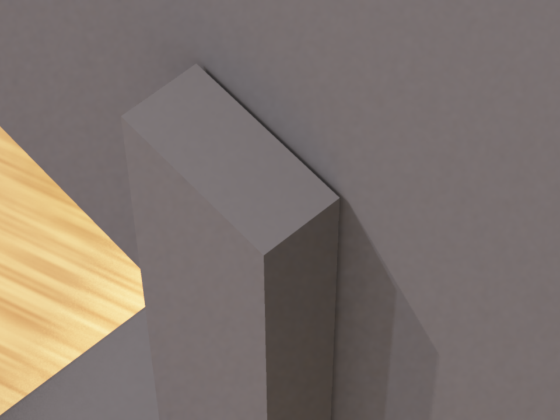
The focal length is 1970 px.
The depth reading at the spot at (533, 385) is 466 mm.
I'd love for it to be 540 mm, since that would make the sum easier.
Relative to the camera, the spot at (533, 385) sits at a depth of 466 mm.
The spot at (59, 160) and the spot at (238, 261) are 179 mm apart.
